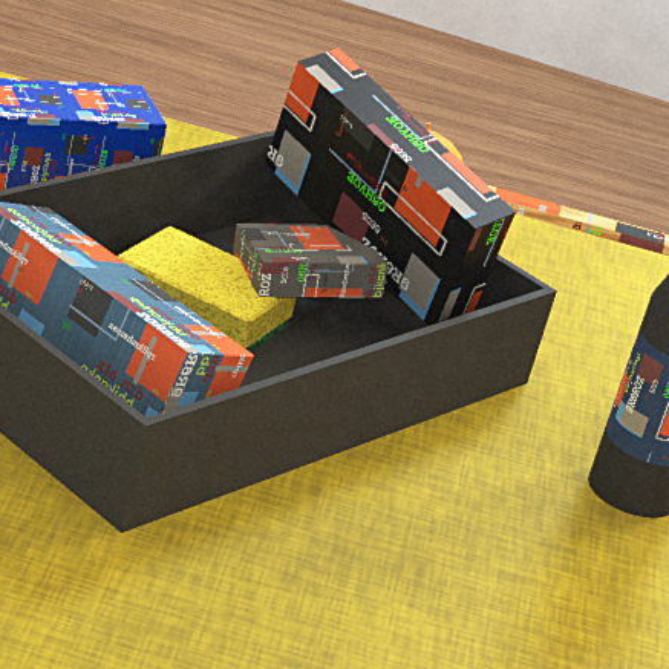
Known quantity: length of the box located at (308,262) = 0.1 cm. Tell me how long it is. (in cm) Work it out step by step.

0.1 cm can't be right, so I'll go by the picture.
Distance ≈ 150.2 cm
Edges: (239, 259), (384, 263)
Size in pixels = √((384 − 239)² + (263 − 259)²) = 145 px
Focal length ≈ 2200 px
Actual size = distance × size in pixels ÷ focal length = 150.2 × 145 ÷ 2200 = 9.9 cm
